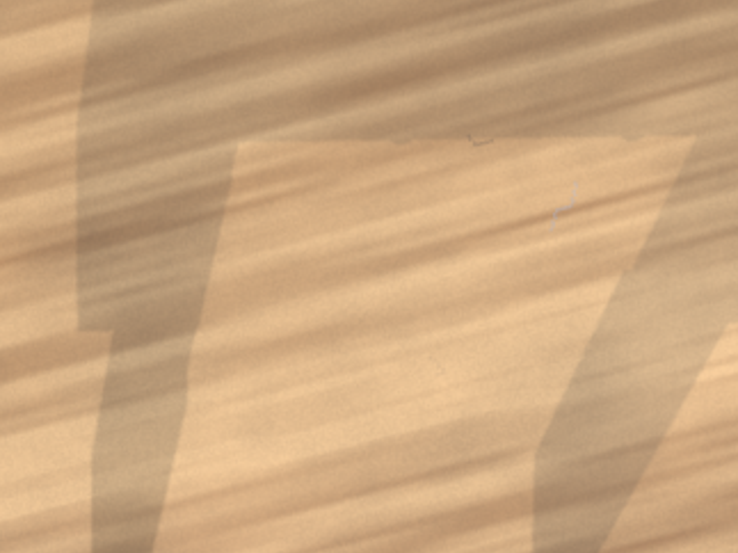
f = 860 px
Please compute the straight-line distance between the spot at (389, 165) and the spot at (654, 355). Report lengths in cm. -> Around 7 cm
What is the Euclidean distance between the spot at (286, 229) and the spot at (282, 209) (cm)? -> Around 0.5 cm
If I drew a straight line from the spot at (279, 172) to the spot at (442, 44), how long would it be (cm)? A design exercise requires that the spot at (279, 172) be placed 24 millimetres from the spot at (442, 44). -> Around 4.4 cm
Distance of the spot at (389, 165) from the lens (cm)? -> Around 19 cm
